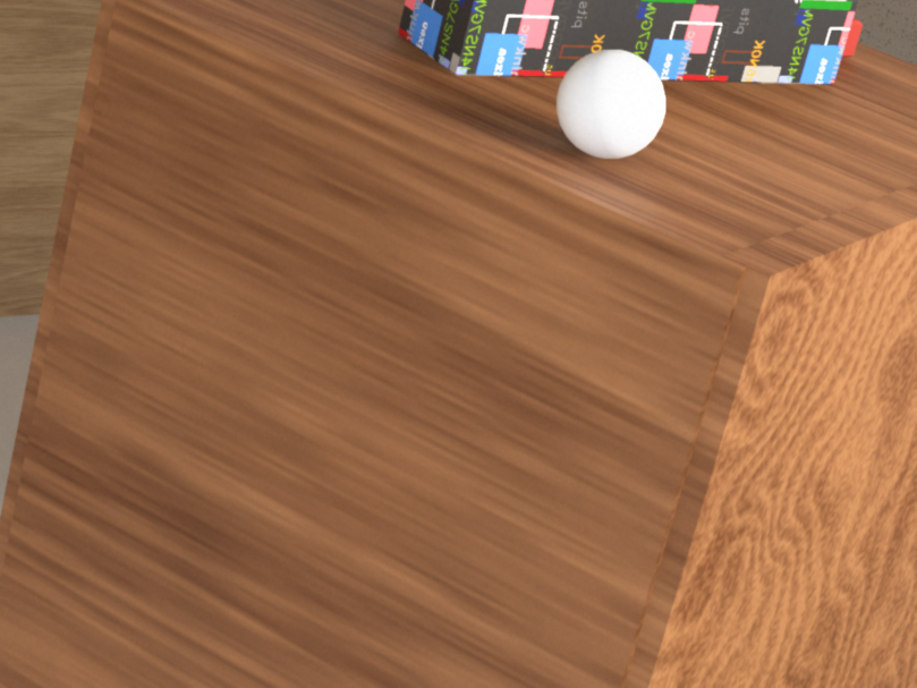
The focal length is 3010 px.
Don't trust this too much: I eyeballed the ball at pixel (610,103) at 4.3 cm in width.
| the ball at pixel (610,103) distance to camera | 104.7 cm. |
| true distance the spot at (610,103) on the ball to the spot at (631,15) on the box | 11.4 cm. |
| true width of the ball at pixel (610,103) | 3.8 cm. |
